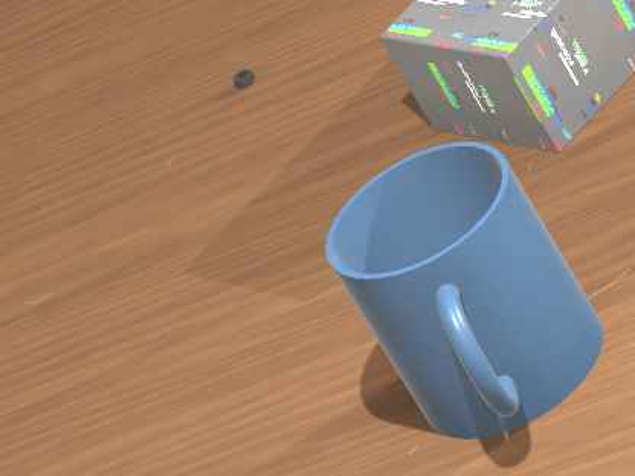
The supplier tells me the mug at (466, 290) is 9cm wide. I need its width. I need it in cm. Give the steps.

Actual span = 9.0 cm (as stated)
So the width is 9.0 cm.
